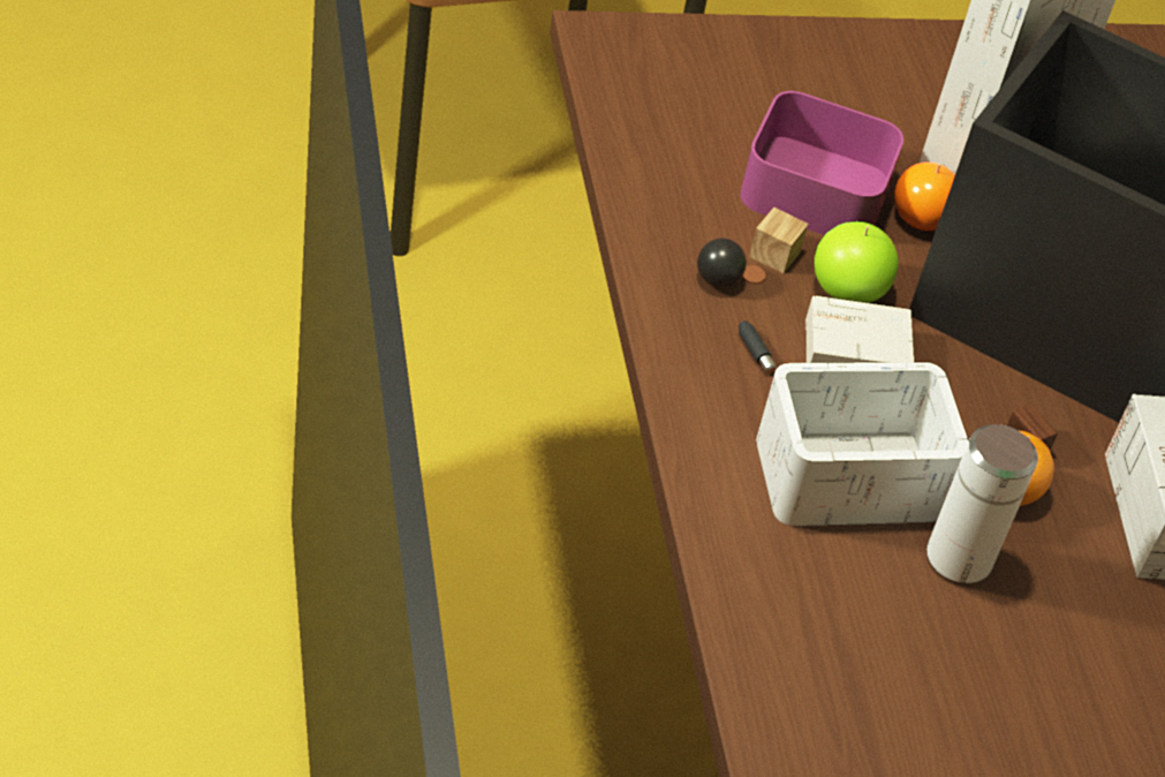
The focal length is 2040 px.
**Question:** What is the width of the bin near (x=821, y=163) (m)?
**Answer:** The width of the bin near (x=821, y=163) is 0.13 m.

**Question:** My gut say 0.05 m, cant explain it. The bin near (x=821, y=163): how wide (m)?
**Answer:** The bin near (x=821, y=163) measures 0.13 m across.

